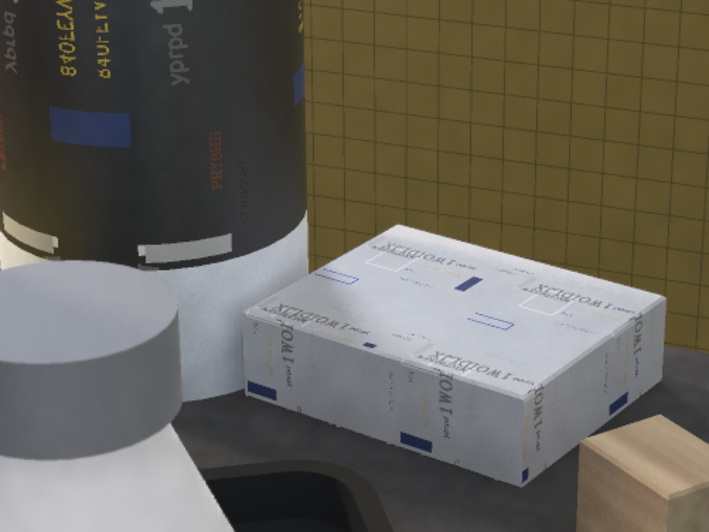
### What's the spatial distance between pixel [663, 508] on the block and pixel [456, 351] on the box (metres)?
0.09 m

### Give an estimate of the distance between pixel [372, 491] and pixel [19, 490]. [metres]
0.26 m

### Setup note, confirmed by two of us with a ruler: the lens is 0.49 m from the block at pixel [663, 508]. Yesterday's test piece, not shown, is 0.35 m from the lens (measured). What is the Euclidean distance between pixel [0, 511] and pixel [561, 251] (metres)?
0.77 m

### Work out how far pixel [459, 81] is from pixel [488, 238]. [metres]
0.08 m

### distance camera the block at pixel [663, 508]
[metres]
0.49 m

